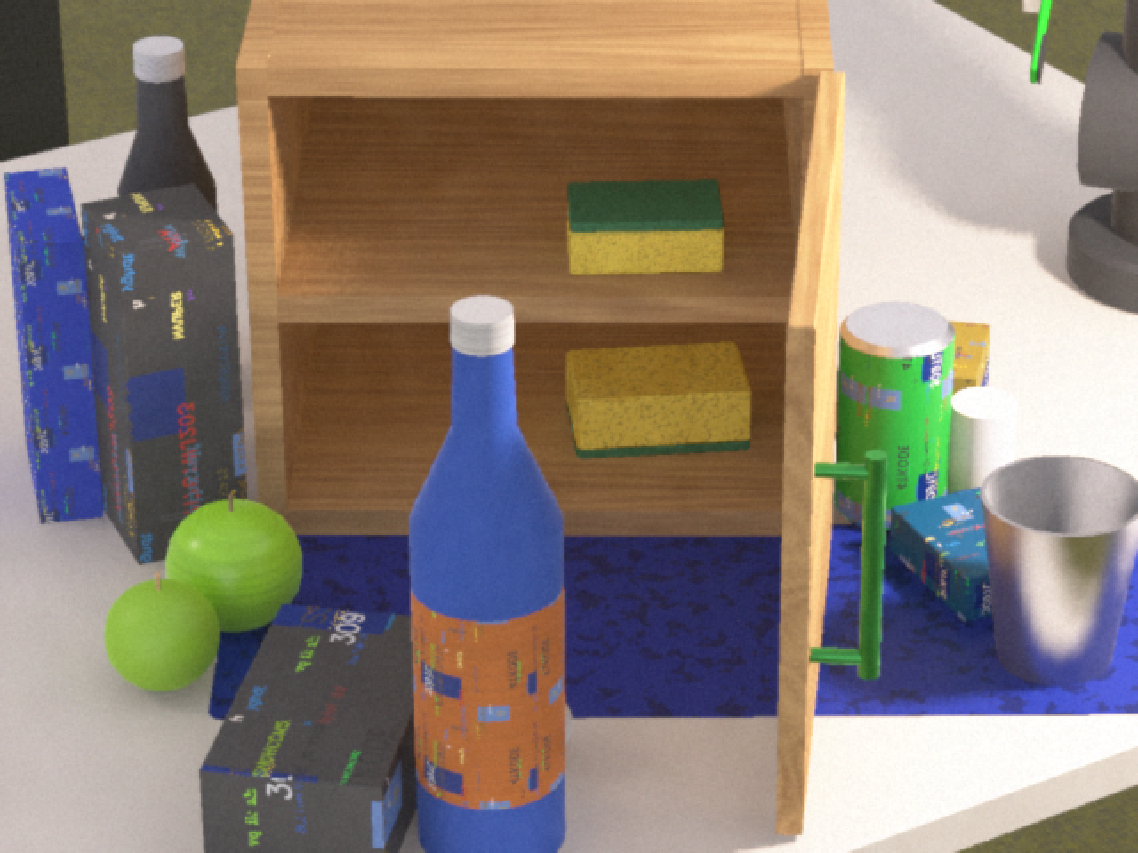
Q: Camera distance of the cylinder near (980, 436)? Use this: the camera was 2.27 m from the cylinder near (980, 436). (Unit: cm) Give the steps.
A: Depth = 227.0 cm (from the question)
No estimate is needed, so the answer is 227.0 cm.
